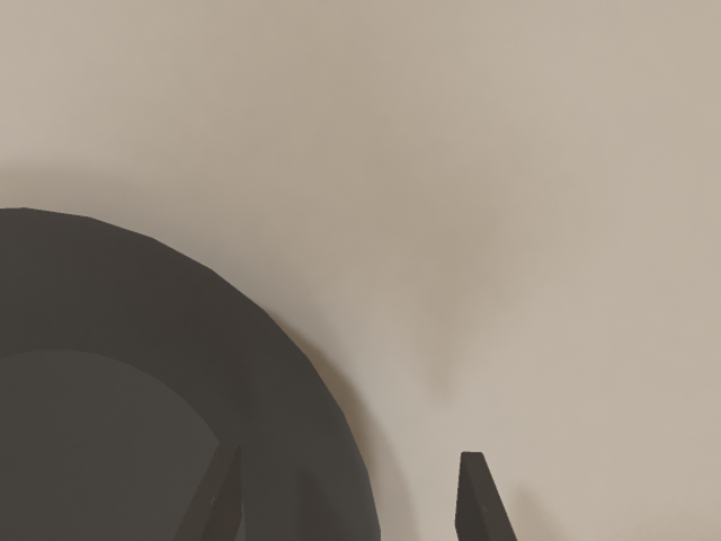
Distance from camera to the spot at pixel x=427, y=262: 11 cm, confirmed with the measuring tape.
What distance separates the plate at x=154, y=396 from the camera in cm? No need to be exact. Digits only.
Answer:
11
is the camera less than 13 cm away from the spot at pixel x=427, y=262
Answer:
Yes.
